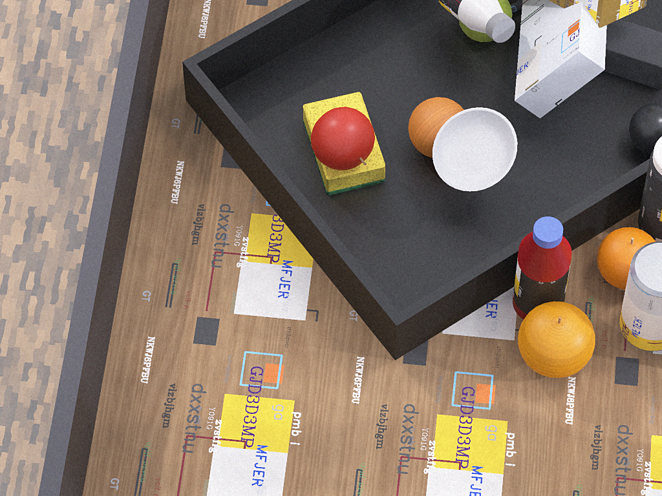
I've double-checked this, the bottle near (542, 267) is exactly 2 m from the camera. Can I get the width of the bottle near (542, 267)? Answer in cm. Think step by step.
Distance ≈ 200.0 cm (from the question)
Edge pixels: (516, 265), (568, 272)
Apparent size = √((568 − 516)² + (272 − 265)²) = 52 px
Focal length ≈ 2510 px
Physical size = distance × apparent size ÷ focal length = 200.0 × 52 ÷ 2510 = 4.1 cm
